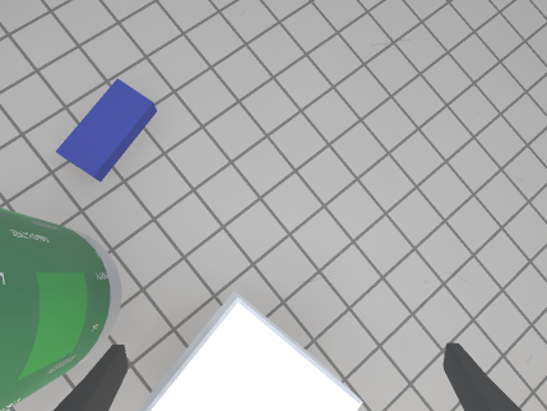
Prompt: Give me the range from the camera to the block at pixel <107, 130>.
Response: 14.7 centimeters

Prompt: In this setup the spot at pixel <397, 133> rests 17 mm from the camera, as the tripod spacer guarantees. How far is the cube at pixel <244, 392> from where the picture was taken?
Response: 10.3 centimeters

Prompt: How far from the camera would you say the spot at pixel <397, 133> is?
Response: It looks closer to 17.2 centimeters, so I'd double-check that 17 mm.

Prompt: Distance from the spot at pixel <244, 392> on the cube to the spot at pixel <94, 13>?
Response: 15.9 centimeters

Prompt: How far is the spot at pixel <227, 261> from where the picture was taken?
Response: 15.3 centimeters

